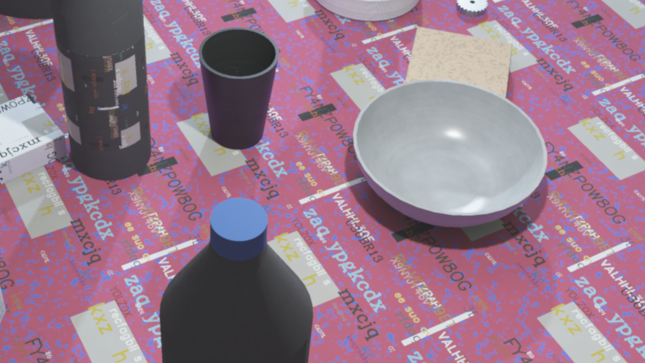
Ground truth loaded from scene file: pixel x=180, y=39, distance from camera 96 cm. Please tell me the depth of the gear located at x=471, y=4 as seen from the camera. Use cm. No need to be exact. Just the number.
102

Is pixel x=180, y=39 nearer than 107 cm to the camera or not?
yes

